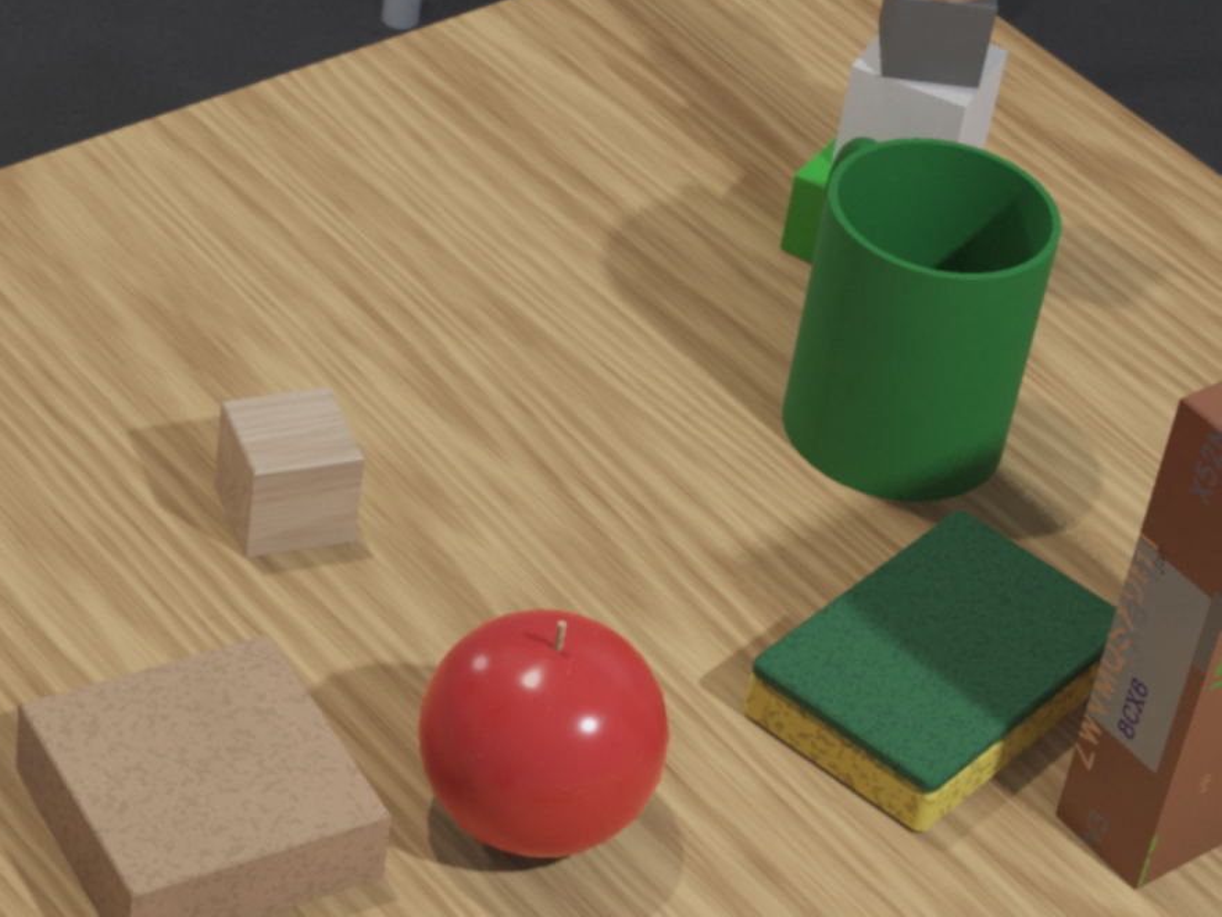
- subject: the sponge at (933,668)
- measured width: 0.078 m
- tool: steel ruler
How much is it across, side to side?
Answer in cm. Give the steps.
Real span = 7.8 cm (your figure)
There's nothing to calculate: the width is 7.8 cm.
